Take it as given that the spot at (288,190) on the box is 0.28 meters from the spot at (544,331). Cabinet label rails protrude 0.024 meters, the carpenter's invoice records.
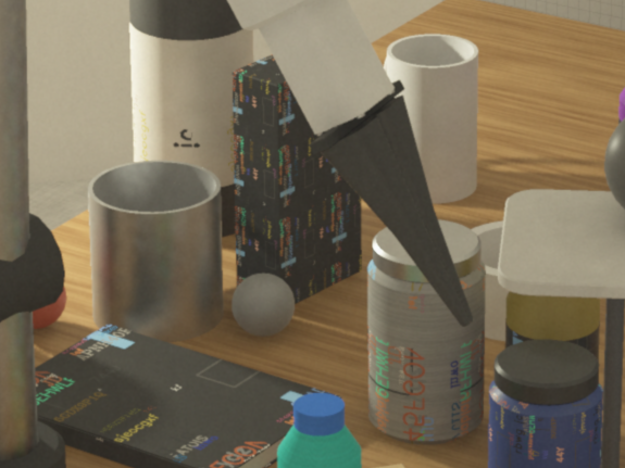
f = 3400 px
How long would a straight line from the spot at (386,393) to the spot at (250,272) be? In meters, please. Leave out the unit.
0.23
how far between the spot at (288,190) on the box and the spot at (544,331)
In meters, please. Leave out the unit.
0.28
